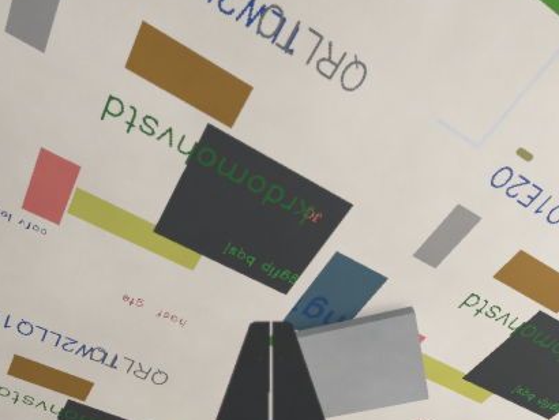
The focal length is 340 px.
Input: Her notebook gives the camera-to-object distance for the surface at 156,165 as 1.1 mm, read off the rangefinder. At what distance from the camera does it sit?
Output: That 1.1 mm doesn't fit this picture. I'd estimate 155 mm.
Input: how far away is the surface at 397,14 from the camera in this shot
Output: 130 mm.
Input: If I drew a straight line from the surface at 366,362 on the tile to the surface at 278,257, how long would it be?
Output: 86 mm.
